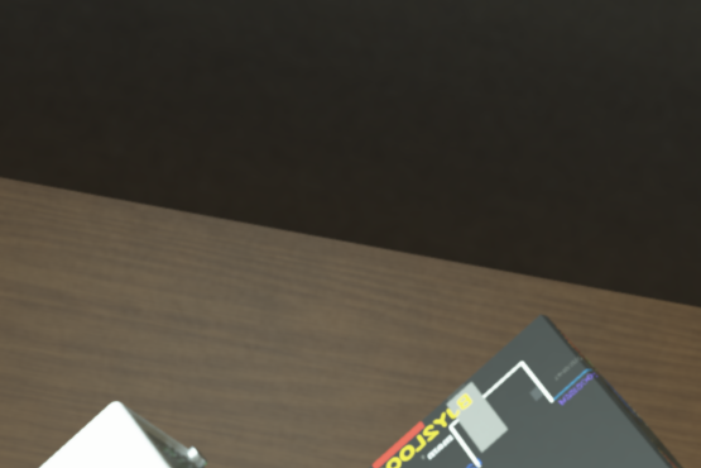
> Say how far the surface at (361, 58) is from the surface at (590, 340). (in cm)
58.3
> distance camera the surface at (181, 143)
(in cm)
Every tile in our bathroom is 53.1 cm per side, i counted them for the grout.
150.9
